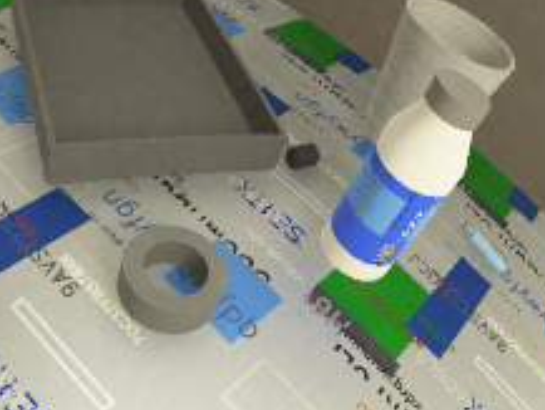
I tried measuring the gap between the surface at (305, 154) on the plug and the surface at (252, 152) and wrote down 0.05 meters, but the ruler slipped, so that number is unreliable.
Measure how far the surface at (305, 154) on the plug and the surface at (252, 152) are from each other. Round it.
approx. 0.04 meters
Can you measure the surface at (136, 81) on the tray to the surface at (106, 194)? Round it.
approx. 0.1 meters
